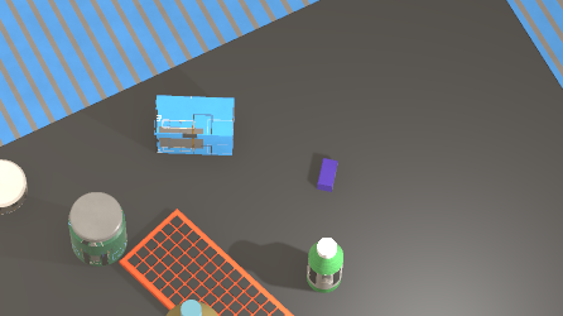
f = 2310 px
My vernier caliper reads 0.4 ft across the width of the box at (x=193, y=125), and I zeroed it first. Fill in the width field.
0.4 ft
